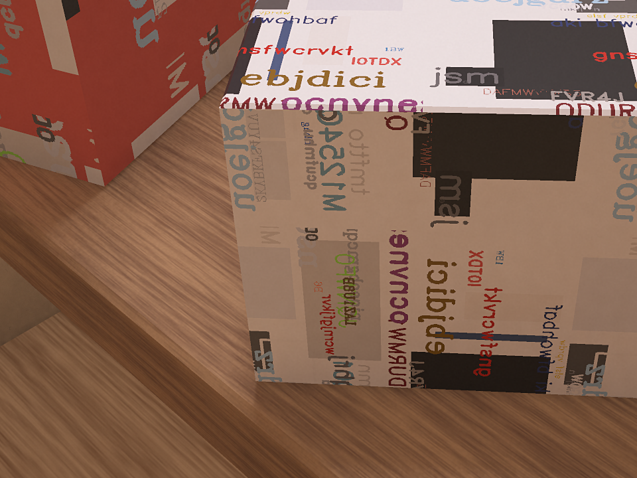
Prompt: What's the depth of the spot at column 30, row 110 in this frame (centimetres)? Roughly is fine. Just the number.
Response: 29

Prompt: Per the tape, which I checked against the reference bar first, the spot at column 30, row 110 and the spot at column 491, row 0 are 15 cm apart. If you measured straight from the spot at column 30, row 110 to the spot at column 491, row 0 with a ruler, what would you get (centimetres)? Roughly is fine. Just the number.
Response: 15

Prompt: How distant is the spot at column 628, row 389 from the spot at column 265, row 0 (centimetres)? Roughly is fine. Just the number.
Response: 12

